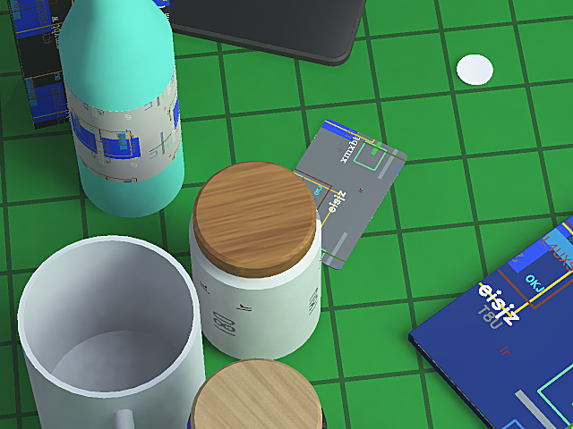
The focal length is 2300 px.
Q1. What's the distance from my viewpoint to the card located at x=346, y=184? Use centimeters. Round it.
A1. 132 centimetres

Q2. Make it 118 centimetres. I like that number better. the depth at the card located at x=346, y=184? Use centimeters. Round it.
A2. 132 centimetres

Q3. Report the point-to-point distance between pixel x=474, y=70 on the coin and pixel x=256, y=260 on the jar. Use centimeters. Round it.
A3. 25 centimetres

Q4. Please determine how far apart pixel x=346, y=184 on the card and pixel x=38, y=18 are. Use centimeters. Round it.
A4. 20 centimetres

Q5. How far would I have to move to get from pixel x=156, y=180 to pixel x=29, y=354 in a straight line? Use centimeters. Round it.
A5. 17 centimetres

